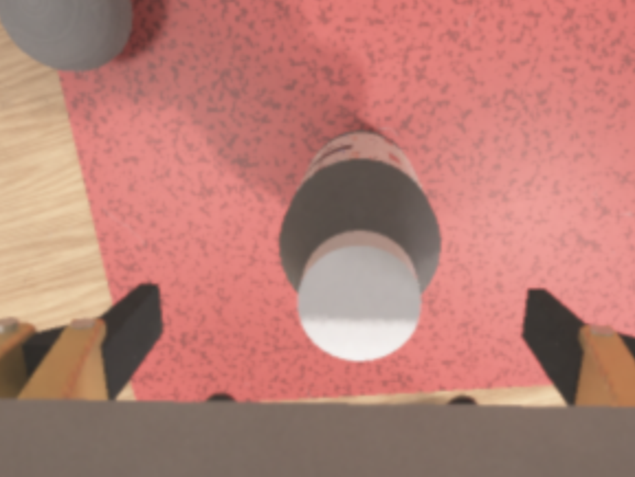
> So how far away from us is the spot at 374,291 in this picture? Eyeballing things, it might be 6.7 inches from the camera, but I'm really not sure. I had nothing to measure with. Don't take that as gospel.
5.4 inches
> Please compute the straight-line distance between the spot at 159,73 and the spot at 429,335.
7.4 inches
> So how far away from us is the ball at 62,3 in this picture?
9 inches
